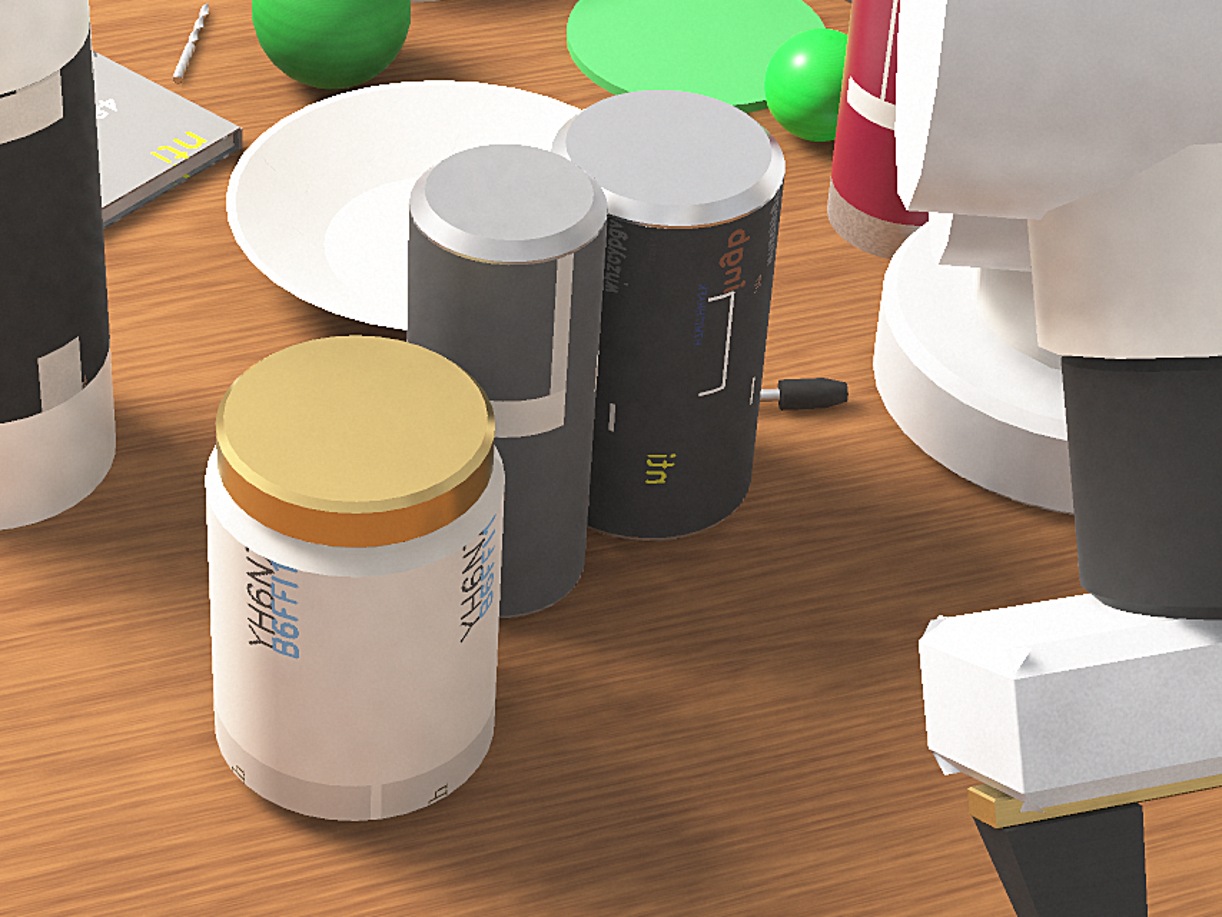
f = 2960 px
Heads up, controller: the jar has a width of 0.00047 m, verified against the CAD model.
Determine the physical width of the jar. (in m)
0.00047 m can't be right. It looks like about 0.074 m.
